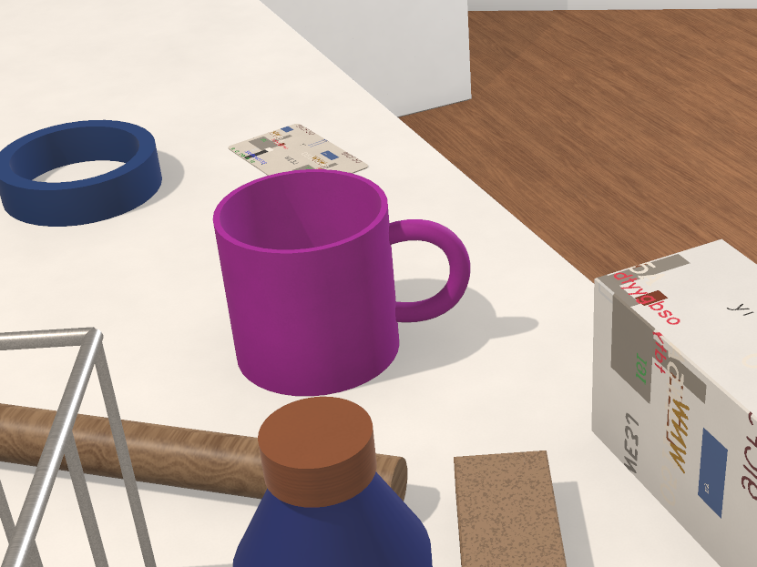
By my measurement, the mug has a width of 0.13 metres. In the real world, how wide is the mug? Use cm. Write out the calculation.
Actual size = 13.0 cm (as stated)
There's nothing to calculate: the width is 13.0 cm.
